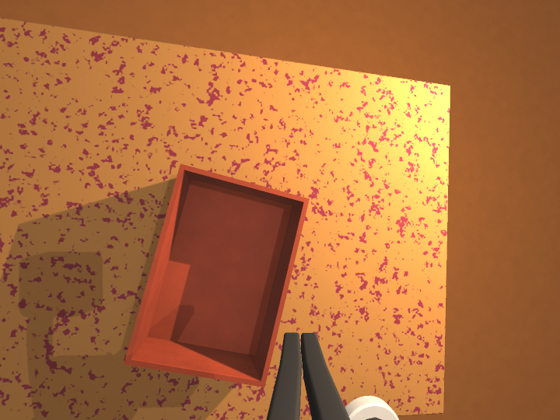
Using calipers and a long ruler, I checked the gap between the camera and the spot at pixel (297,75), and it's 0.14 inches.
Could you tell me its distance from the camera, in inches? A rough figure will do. About 17 inches, going by the photo. Is 0.14 inches a typo?
